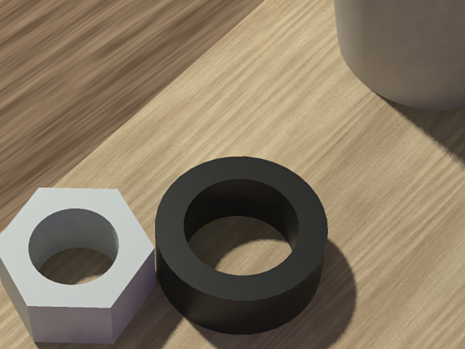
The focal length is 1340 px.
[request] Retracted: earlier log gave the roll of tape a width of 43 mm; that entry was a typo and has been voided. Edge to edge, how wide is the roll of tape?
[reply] 47 mm.
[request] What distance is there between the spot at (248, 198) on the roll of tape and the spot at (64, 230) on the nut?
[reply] 54 mm.
